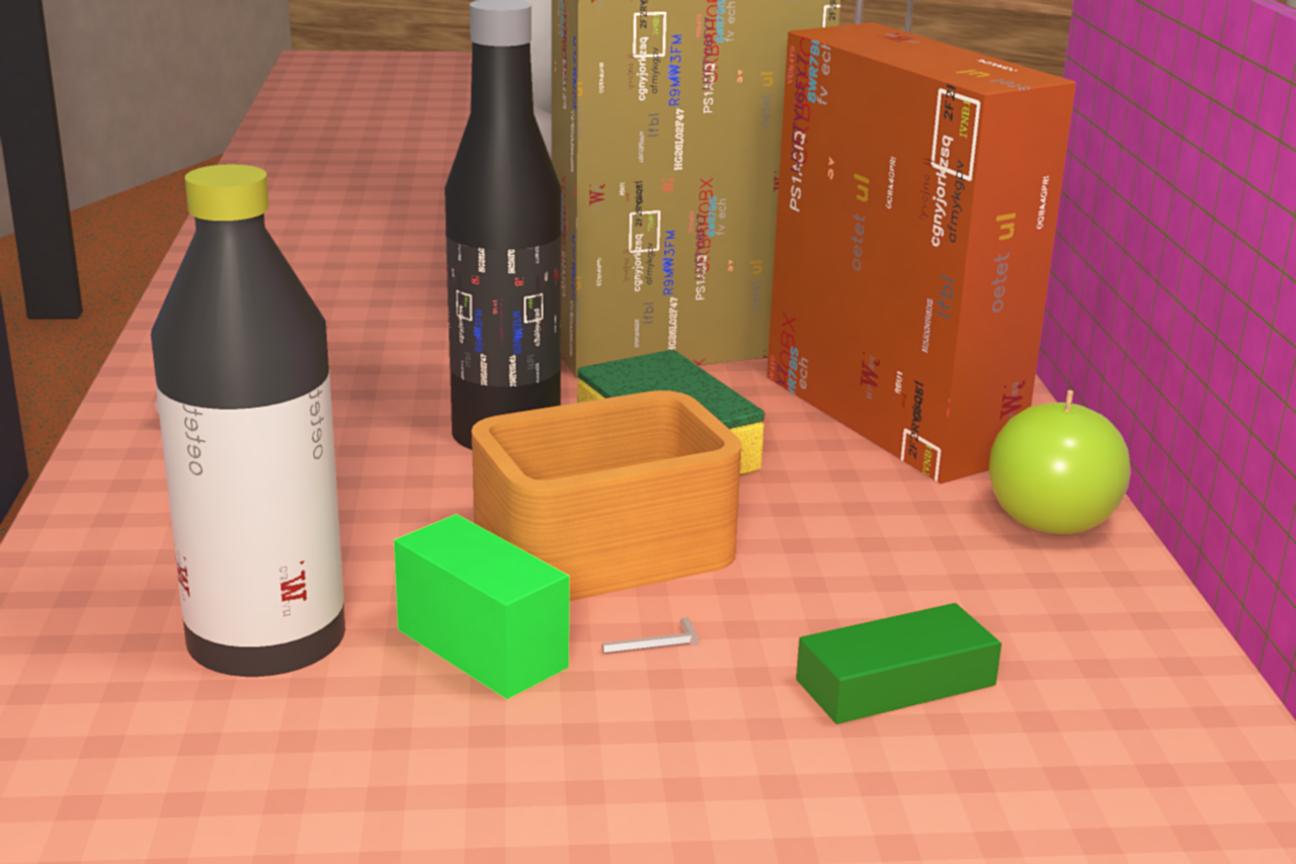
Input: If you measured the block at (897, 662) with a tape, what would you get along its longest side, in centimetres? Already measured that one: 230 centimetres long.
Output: It looks closer to 8.4 centimetres, so I'd double-check that 230 centimetres.
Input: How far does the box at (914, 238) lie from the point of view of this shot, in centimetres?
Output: 82.3 centimetres.
